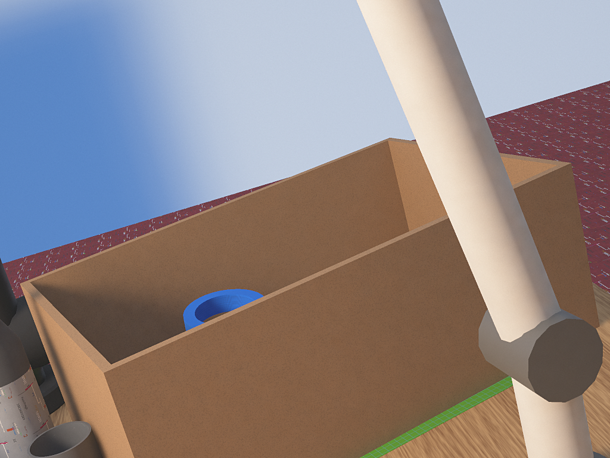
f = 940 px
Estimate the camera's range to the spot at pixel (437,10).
69.9 centimeters
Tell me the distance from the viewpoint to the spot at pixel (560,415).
81.4 centimeters
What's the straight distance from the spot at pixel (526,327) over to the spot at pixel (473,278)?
29.6 centimeters
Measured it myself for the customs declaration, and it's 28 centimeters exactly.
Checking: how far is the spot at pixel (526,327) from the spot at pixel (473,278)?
28 centimeters
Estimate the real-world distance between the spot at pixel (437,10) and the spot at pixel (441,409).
51.4 centimeters
